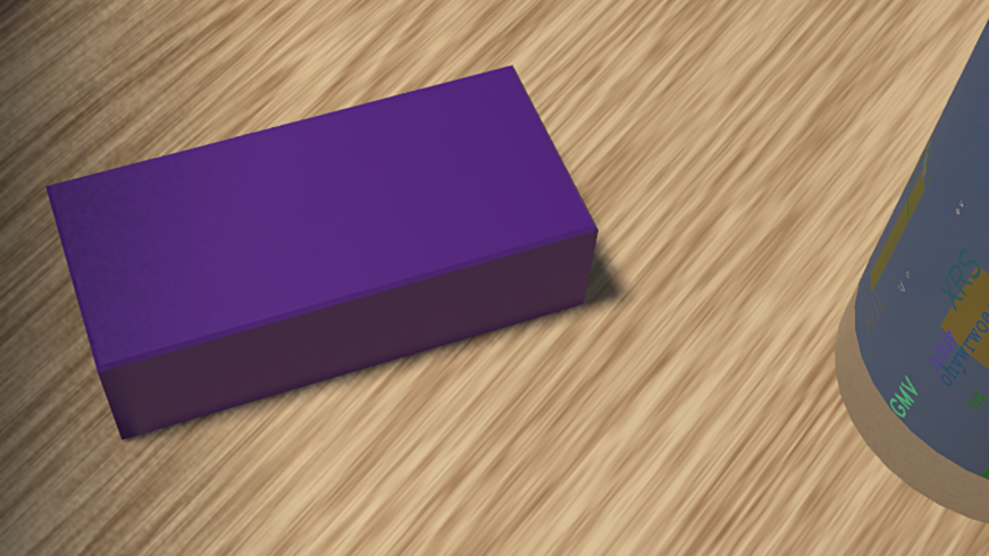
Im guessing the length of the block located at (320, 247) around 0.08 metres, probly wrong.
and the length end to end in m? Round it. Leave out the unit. 0.1
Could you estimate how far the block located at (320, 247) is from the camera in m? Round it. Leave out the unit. 0.27
